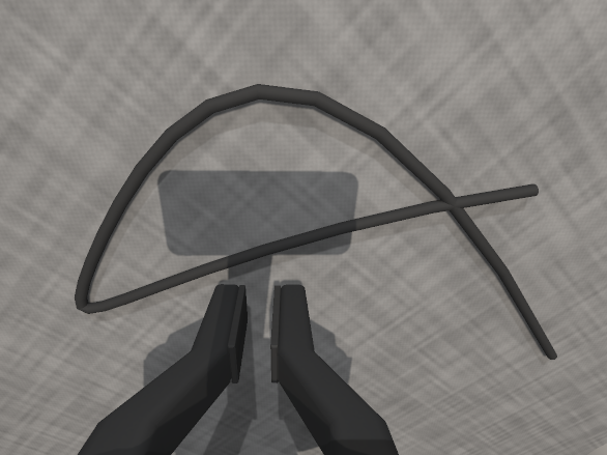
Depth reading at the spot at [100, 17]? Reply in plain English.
The range from the camera to the spot at [100, 17] is 8.6 centimeters.
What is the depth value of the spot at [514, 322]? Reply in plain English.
Along the camera's viewing axis, the spot at [514, 322] is 15.1 centimeters out.
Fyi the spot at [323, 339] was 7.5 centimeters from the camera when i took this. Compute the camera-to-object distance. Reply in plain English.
Relative to the camera, the spot at [323, 339] sits at a depth of 7.5 centimeters.
